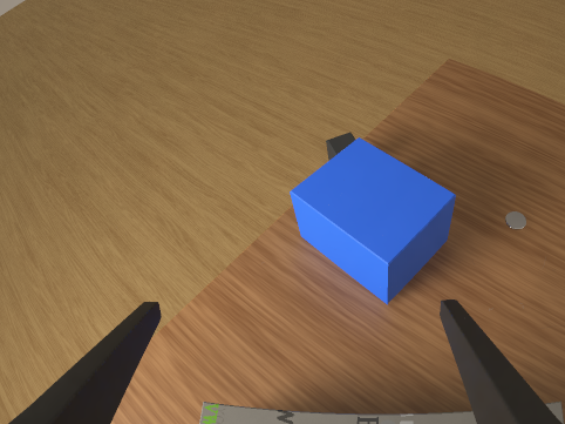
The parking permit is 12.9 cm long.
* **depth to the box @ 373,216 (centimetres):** 28.2
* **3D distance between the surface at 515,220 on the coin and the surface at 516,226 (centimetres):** 0.6
